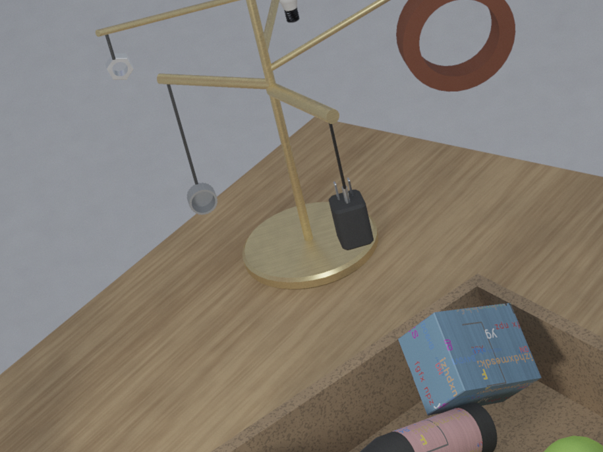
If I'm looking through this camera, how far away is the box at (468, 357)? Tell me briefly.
Roughly 1150 mm from the viewpoint.
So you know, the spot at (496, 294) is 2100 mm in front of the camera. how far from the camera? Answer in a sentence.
That's given as 2100 mm.
